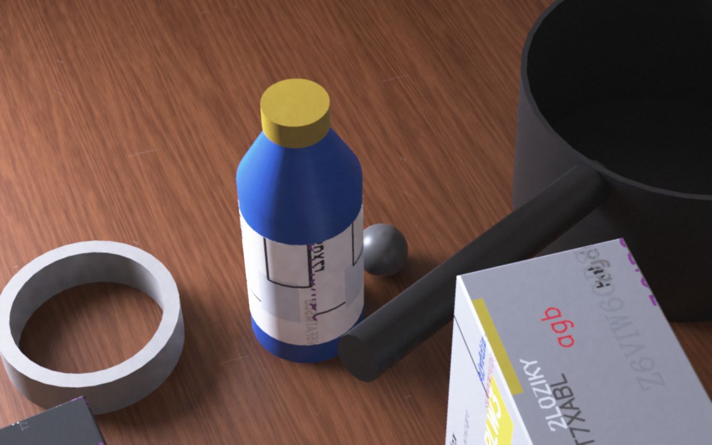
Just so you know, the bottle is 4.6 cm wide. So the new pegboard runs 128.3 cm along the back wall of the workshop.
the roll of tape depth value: 60 cm.
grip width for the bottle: 4.6 cm.
